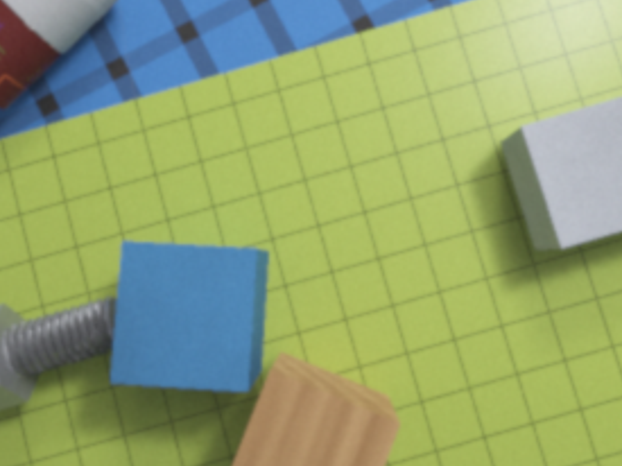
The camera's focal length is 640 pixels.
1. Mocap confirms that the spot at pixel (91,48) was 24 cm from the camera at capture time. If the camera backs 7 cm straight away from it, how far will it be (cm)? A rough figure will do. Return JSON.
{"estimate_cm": 31}
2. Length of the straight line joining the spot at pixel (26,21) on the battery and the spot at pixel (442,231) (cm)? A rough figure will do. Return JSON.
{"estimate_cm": 16}
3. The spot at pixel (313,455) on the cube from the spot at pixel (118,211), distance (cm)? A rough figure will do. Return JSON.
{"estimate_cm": 11}
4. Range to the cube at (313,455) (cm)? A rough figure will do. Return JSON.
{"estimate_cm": 19}
